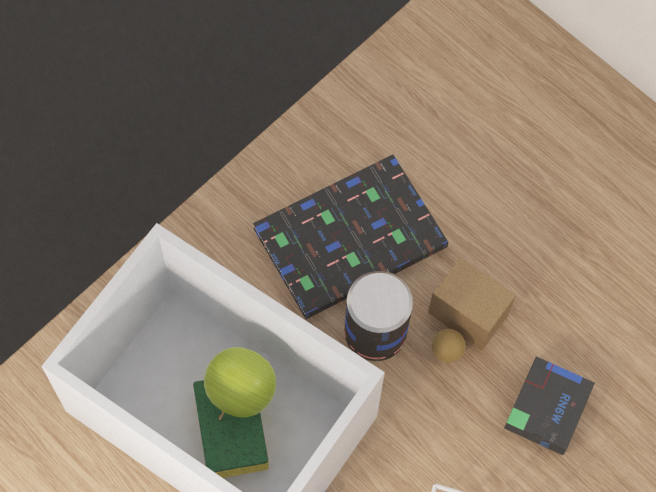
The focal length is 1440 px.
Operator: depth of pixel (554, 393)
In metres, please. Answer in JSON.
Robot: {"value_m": 1.66}
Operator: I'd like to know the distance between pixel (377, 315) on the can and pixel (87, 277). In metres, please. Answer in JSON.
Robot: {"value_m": 0.93}
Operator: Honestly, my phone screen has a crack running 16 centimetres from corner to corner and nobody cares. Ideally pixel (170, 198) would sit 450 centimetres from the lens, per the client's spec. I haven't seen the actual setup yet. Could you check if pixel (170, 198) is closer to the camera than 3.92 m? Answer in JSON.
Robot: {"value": true}
